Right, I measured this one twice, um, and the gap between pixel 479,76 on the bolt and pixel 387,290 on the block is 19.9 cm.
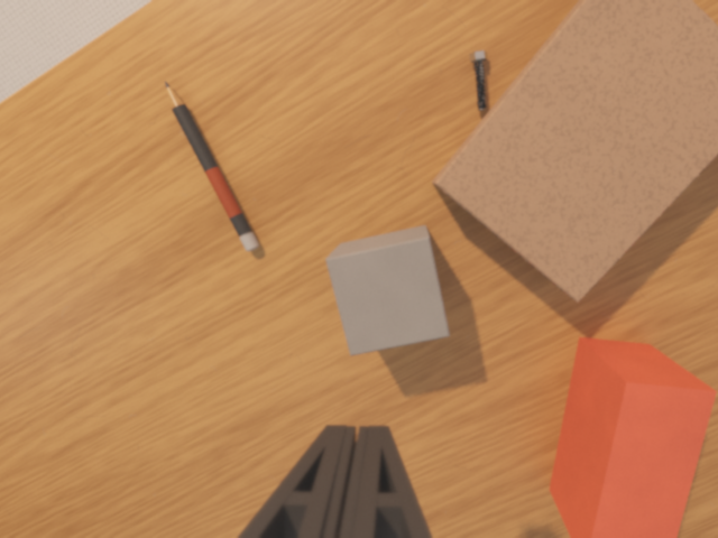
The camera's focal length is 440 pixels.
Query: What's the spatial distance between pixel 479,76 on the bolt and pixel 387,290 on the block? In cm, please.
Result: 19.9 cm
